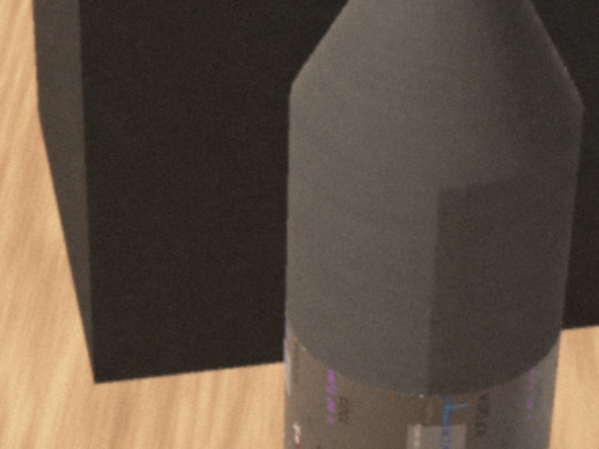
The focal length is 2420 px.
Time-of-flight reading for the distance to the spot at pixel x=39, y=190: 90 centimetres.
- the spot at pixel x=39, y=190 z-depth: 90 centimetres
